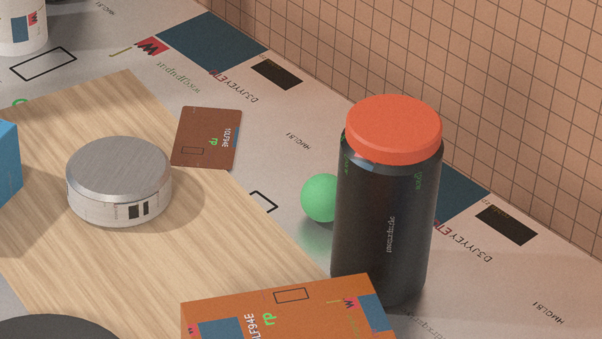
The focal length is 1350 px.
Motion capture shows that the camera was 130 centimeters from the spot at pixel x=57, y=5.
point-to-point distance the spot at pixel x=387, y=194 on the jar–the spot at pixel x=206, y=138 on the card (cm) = 26.6
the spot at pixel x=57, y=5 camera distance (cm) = 130
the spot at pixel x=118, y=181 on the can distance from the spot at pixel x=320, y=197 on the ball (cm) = 15.6
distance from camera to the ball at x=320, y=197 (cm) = 104.5
